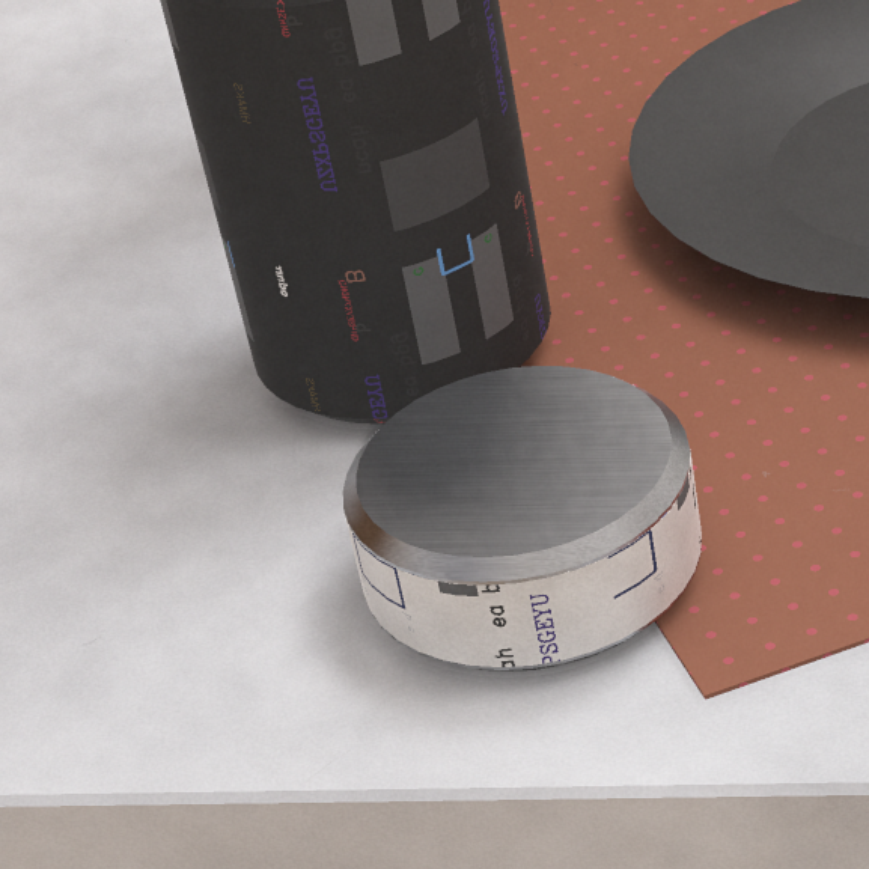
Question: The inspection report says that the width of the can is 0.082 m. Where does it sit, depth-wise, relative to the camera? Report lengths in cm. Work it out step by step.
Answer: Real size ≈ 8.2 cm (given)
Opposite edges: (354, 549), (694, 487)
Apparent size = sqrt((694 - 354)^2 + (549 - 487)^2) = 346 px
Focal length ≈ 2550 px
Depth = focal length * real size / apparent size = 2550 * 8.2 / 346 = 60.4 cm
